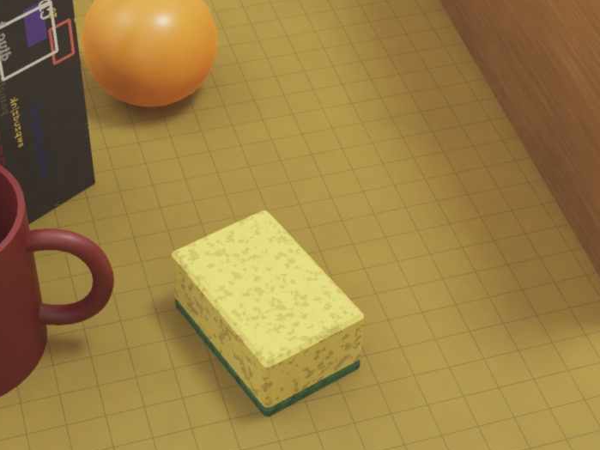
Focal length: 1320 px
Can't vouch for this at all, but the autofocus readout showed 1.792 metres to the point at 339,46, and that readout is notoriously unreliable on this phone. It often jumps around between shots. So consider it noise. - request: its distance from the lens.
0.821 metres

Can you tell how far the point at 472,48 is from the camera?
0.806 metres

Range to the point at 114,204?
0.718 metres

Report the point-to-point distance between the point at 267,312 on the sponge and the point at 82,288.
0.114 metres

